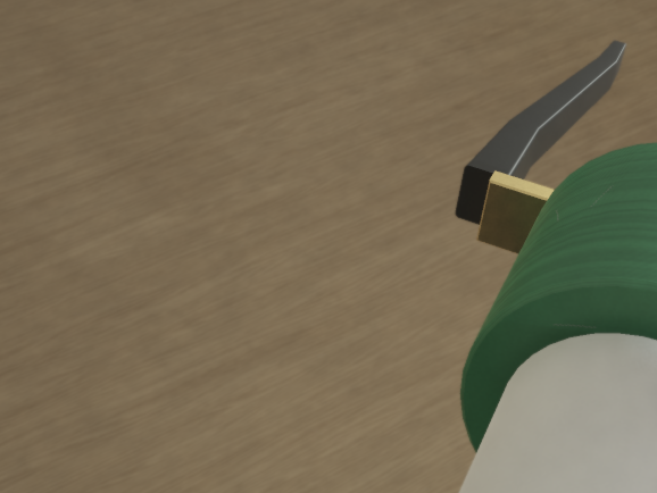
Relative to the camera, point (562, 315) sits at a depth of 22.3 centimetres.
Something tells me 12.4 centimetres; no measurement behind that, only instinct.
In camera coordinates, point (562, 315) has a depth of 22.3 centimetres.
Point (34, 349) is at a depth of 188.8 centimetres.
